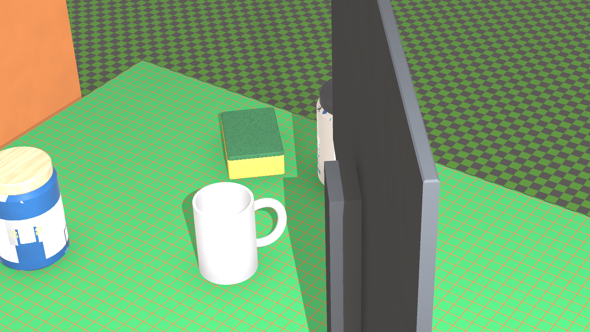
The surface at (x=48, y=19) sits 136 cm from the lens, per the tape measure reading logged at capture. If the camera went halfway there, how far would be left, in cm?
68 cm.

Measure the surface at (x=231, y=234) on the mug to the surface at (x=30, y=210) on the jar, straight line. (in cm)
Approx. 18 cm.

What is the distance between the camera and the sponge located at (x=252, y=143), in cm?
Approx. 112 cm.

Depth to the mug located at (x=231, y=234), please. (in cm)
Approx. 96 cm.

